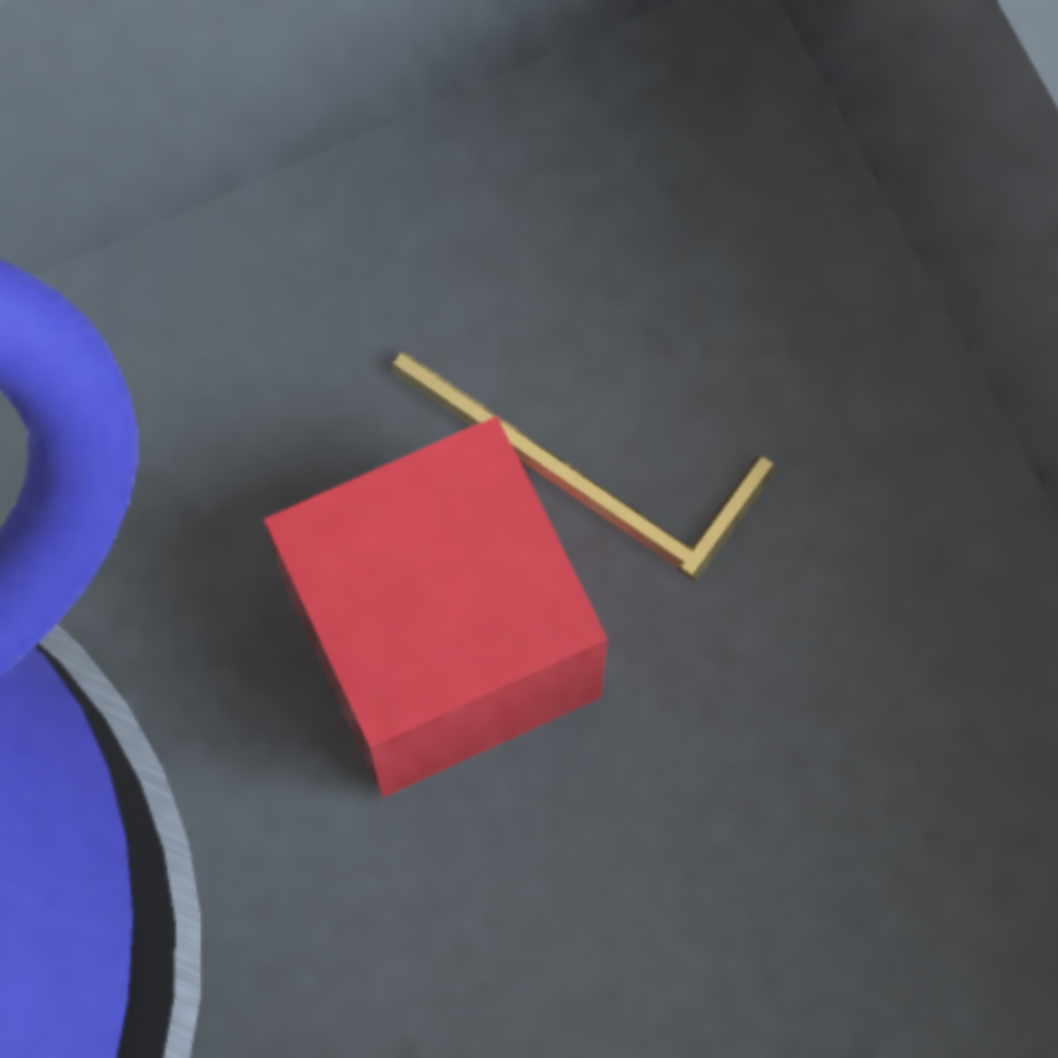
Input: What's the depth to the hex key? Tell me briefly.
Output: 37.5 cm or so.
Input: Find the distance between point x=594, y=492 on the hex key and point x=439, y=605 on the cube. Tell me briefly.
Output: The distance is about 4 cm.
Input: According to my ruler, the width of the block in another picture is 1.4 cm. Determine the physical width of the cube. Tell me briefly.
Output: Somewhere near 3.1 cm.
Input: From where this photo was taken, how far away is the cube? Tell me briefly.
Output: Somewhere near 34.3 cm.
